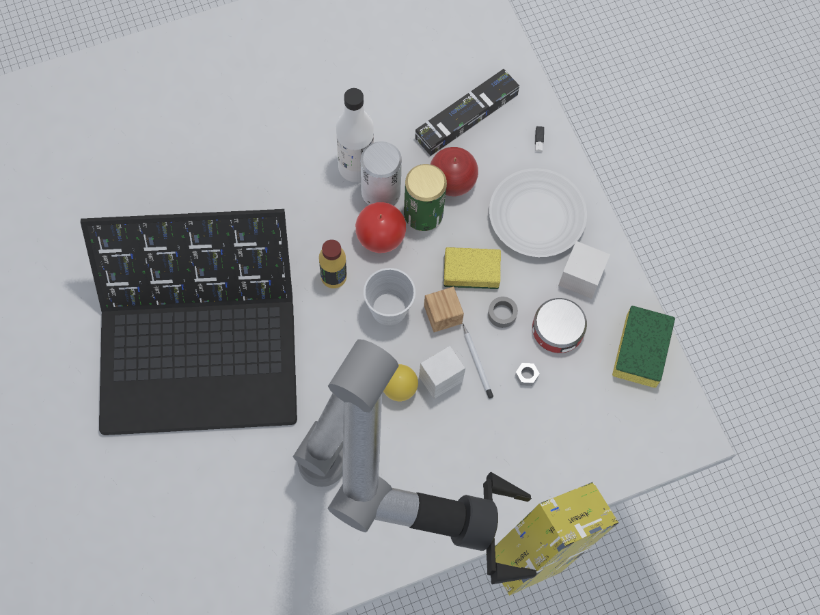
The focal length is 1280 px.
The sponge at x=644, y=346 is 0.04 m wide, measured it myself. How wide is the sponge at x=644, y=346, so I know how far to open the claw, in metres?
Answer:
0.04 m, going by the figure you gave.
